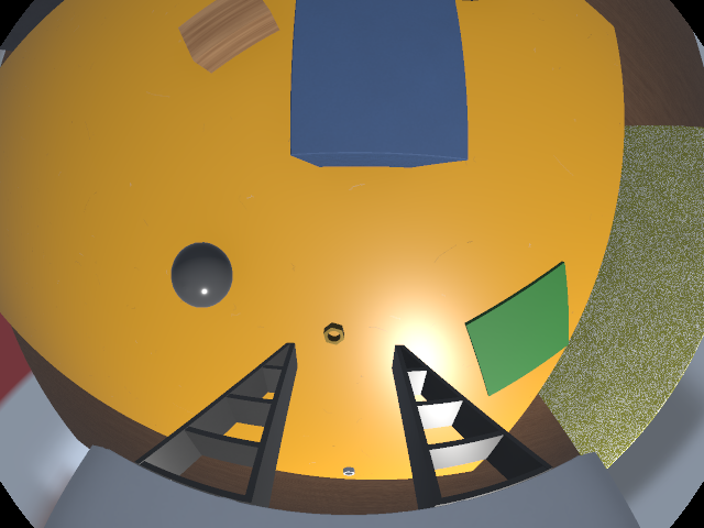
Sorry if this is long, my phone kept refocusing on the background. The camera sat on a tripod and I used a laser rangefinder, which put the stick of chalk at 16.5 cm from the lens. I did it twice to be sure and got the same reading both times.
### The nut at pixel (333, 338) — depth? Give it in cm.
17.3

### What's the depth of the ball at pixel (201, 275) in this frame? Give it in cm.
12.2

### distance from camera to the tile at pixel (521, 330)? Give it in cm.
17.6

